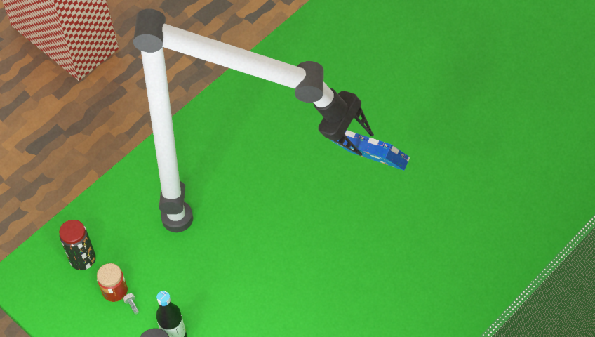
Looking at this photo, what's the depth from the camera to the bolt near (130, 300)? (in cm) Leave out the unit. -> 324
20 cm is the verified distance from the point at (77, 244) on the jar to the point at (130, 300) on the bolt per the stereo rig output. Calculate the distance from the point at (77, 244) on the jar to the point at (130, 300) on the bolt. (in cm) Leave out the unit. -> 20
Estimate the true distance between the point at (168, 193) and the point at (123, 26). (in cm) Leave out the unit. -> 164
